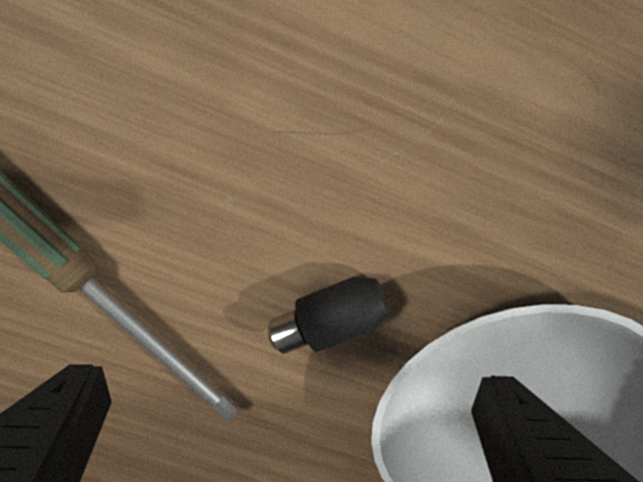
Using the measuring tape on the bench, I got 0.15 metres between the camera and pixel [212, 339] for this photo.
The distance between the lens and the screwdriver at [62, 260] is 0.13 metres.
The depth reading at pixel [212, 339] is 0.15 metres.
